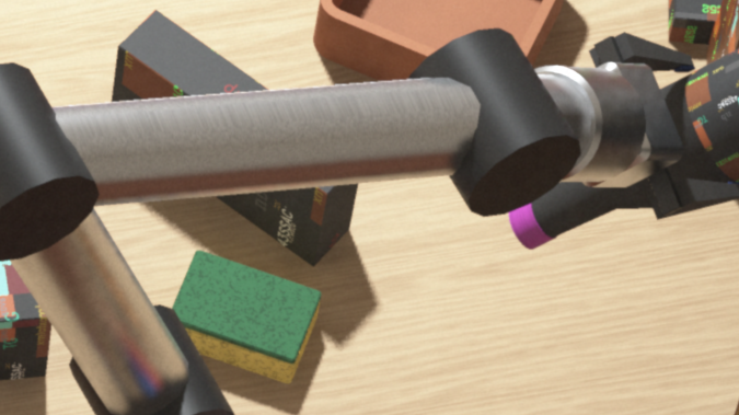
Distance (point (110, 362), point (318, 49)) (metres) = 0.5
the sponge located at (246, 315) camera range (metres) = 3.4
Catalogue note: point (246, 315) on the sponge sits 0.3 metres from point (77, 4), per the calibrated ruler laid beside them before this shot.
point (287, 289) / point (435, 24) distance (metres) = 0.3
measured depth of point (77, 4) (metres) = 3.9
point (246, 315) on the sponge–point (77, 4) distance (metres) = 0.3
